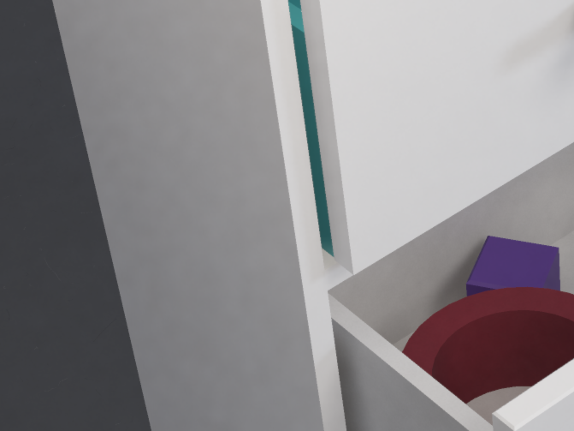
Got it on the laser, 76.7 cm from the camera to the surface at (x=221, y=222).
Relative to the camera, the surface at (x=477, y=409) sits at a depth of 86.4 cm.
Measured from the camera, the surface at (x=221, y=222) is 76.7 cm away.
